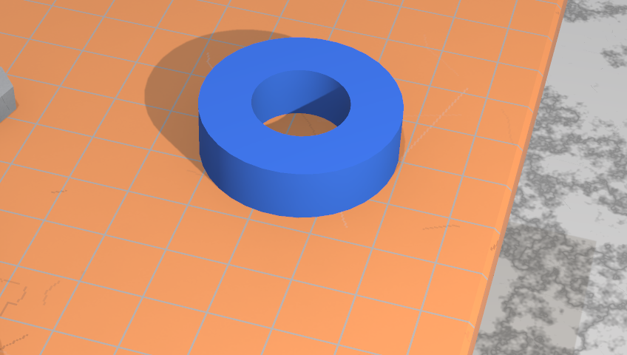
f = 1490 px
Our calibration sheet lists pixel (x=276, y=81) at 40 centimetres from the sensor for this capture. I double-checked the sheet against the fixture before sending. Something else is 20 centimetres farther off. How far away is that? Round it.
60 centimetres
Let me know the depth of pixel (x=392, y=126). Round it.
39 centimetres
